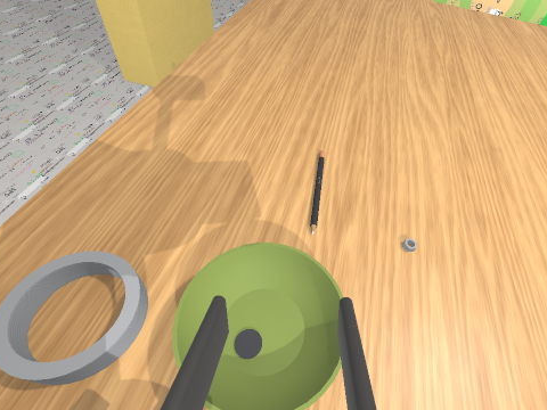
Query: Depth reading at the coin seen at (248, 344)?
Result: Approximately 24 centimeters
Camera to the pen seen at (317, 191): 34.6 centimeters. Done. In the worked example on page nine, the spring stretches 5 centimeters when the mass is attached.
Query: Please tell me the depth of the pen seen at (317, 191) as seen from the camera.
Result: 34.6 centimeters
